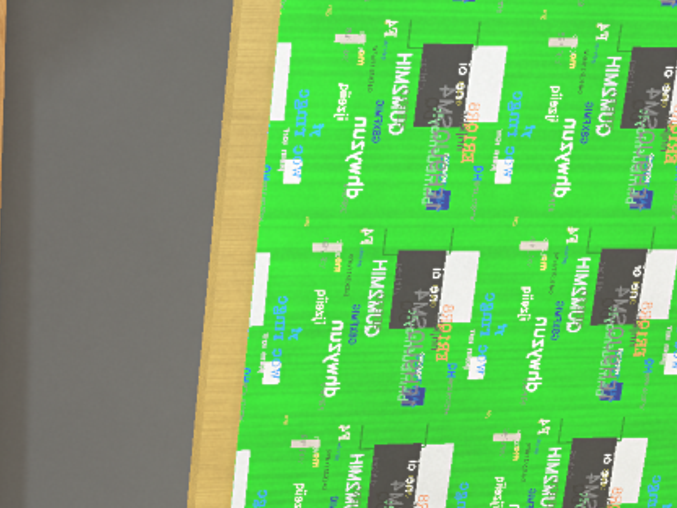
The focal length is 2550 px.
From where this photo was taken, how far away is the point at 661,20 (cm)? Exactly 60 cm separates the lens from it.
60
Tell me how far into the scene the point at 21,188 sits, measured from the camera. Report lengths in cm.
75.5
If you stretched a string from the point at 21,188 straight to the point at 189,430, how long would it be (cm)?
9.4
